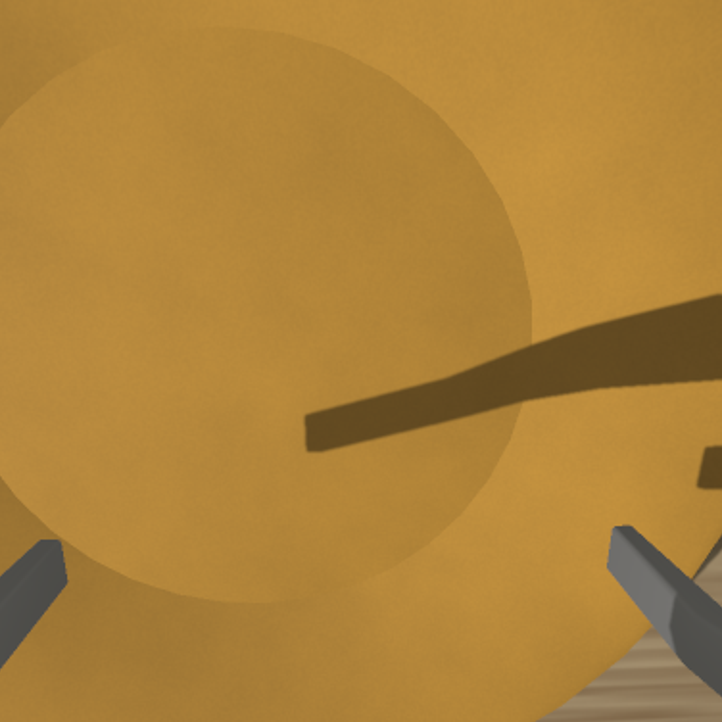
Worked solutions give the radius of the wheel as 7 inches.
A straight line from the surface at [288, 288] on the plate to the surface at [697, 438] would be 4 inches long.
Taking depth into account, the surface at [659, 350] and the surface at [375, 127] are 3 inches apart.
